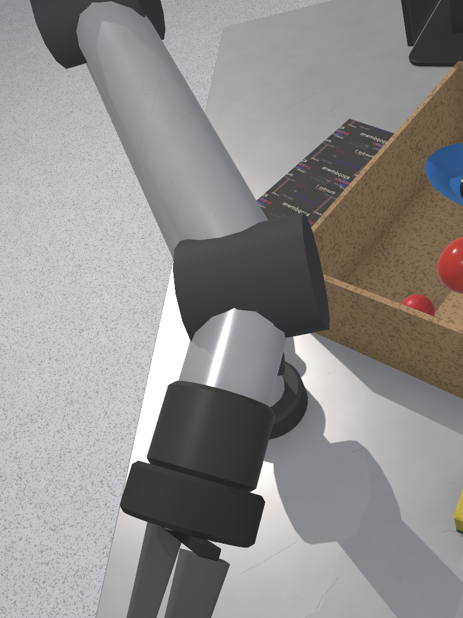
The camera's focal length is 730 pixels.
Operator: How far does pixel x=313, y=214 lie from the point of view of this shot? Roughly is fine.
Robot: That's 39 in.
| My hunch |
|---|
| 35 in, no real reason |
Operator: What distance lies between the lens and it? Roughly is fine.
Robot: 39 in or so.
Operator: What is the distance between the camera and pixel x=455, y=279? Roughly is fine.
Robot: Looks like 31 in.
